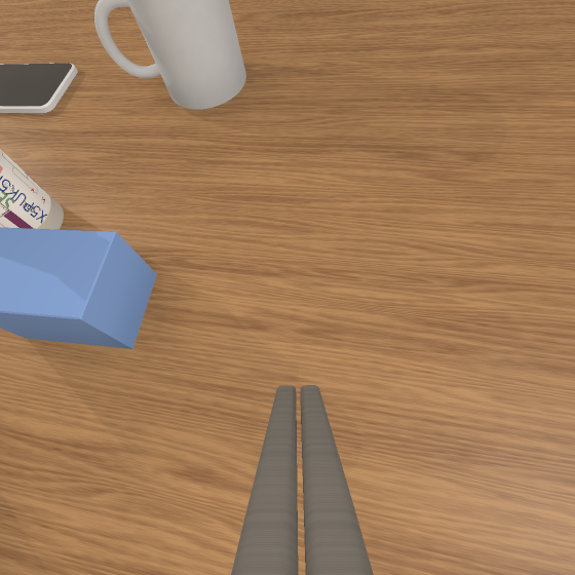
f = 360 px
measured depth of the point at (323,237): 260 millimeters.
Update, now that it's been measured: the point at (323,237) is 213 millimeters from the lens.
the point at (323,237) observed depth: 213 millimeters.
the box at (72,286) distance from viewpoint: 165 millimeters.
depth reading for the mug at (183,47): 239 millimeters.
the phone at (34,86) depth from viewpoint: 313 millimeters.
